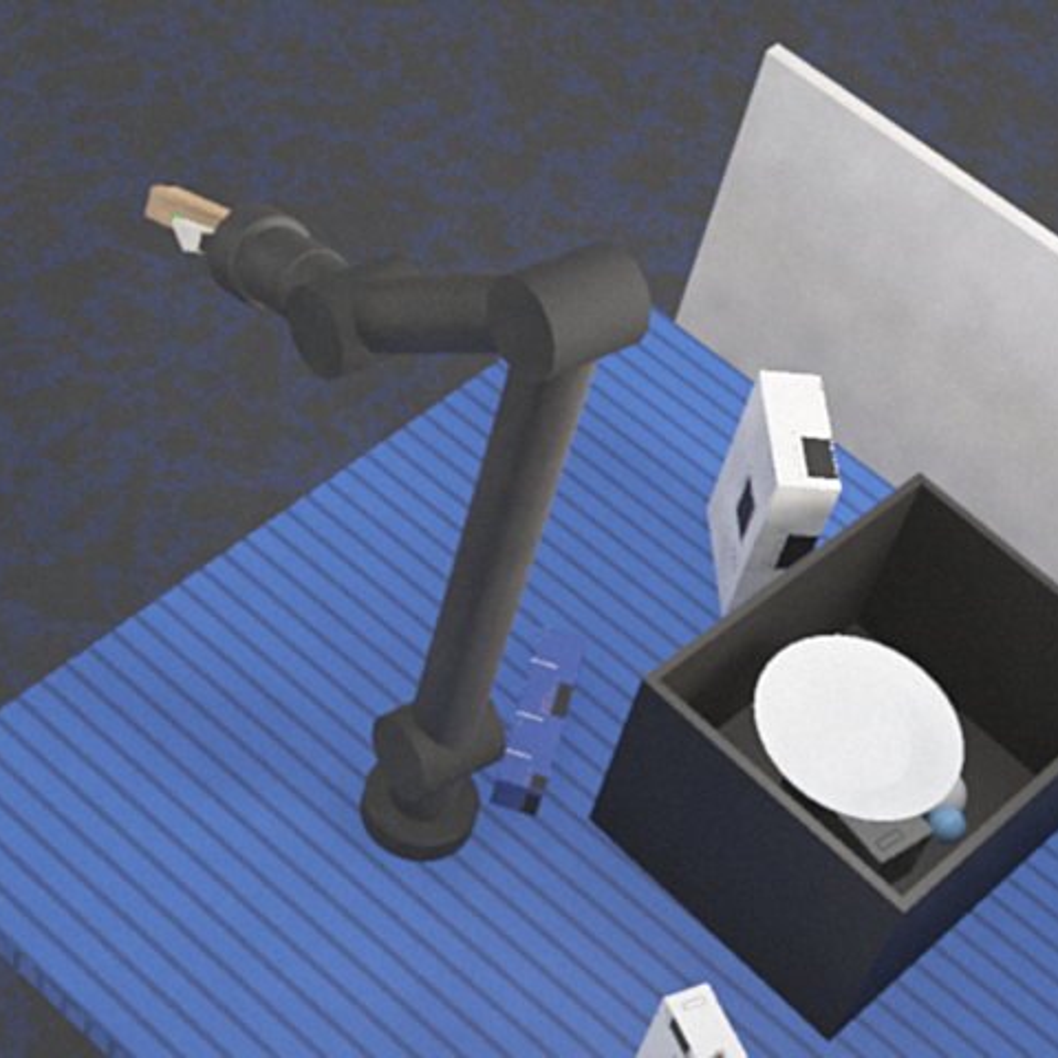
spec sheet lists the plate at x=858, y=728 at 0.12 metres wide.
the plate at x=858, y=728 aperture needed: 0.12 metres
